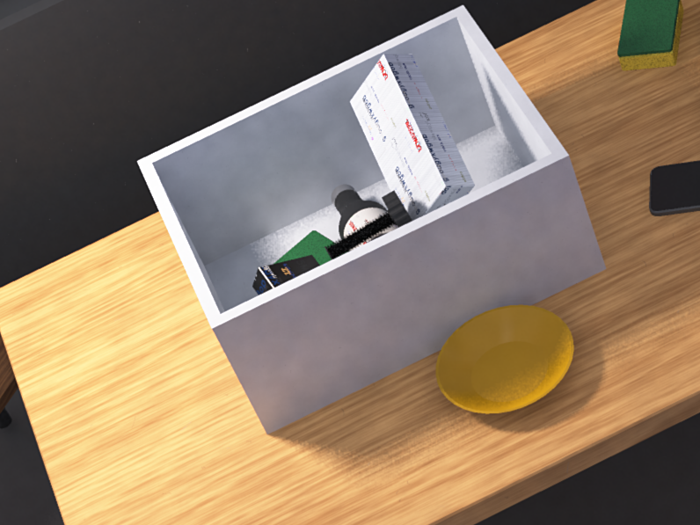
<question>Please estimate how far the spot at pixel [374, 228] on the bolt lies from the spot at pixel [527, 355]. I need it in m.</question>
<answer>Approximately 0.21 m.</answer>
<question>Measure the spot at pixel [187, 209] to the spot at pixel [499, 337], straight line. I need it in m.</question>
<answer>Approximately 0.4 m.</answer>
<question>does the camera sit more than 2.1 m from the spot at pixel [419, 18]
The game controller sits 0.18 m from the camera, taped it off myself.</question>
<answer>Yes.</answer>
